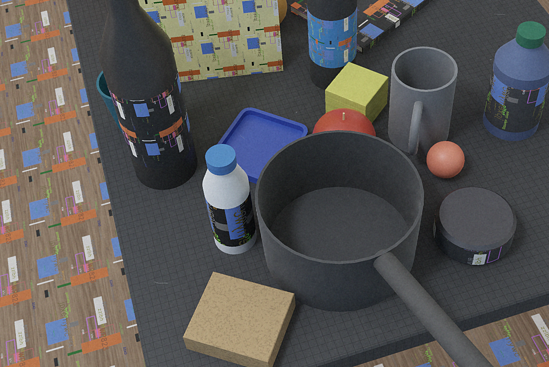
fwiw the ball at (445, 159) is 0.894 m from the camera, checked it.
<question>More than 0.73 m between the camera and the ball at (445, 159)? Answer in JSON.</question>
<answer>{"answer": true}</answer>
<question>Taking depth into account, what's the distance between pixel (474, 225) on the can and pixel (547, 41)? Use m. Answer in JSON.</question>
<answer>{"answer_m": 0.352}</answer>
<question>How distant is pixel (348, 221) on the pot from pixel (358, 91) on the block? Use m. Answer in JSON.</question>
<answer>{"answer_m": 0.167}</answer>
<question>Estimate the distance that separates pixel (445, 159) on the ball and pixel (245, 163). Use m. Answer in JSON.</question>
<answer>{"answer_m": 0.235}</answer>
